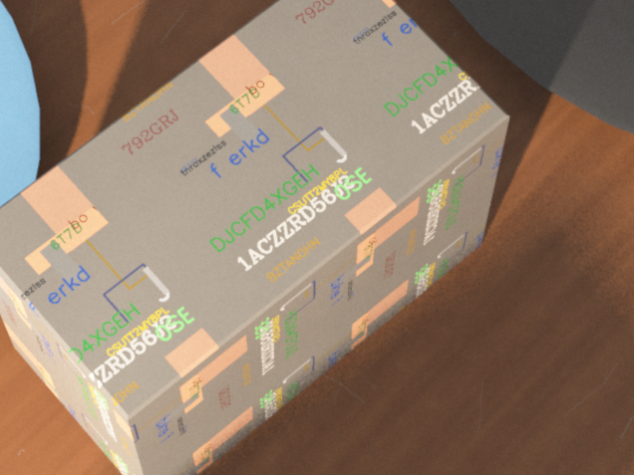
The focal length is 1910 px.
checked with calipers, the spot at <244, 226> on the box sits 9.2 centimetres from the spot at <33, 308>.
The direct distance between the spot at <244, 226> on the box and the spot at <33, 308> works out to 9.2 centimetres.
